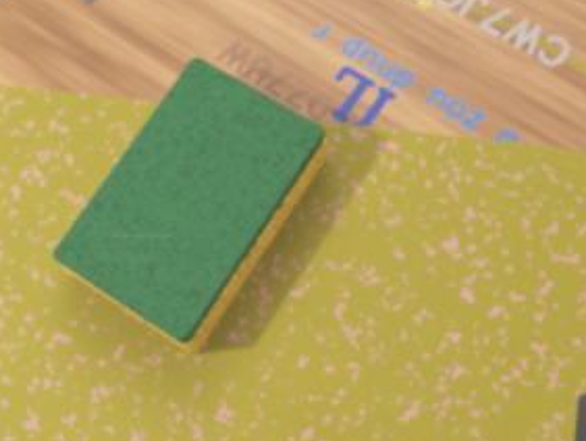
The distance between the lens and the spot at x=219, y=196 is 42.9 centimetres.
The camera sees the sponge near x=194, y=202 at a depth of 43 centimetres.
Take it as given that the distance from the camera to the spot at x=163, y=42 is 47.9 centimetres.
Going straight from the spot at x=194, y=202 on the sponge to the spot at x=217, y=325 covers 4.9 centimetres.
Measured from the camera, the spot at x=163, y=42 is 47.9 centimetres away.
